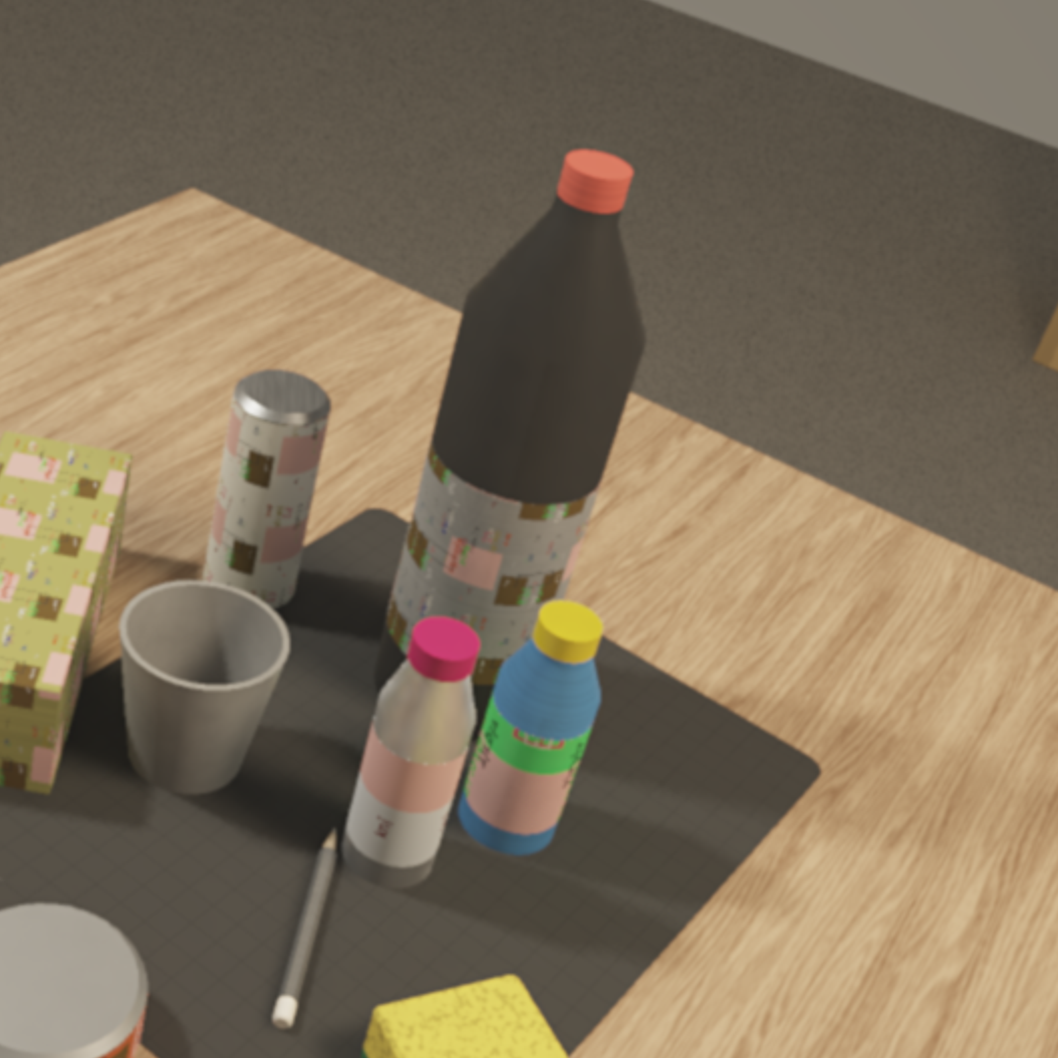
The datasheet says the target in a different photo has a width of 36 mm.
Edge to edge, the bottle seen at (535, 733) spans 48 mm.
